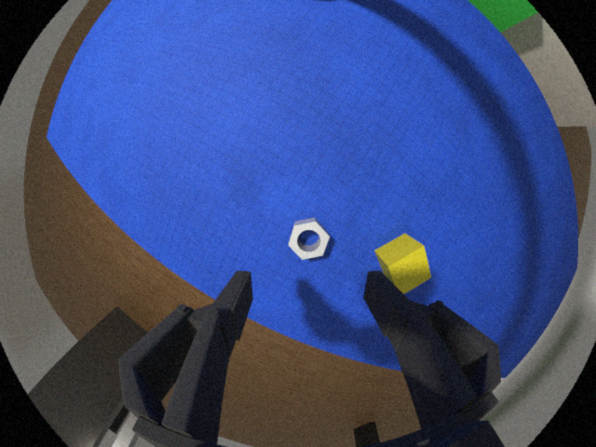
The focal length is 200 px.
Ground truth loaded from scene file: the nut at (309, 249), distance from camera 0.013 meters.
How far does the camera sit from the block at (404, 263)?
about 0.153 meters
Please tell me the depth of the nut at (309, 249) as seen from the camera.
Roughly 0.182 meters. The 0.013 meters figure must have the wrong number or unit.
